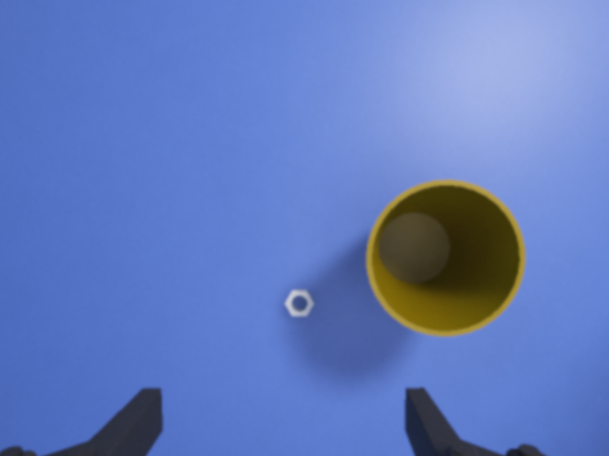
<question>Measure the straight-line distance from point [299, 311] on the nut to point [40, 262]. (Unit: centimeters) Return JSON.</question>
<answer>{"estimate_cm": 21.1}</answer>
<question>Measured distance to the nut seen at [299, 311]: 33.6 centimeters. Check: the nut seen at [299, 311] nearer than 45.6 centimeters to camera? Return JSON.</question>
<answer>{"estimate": true}</answer>
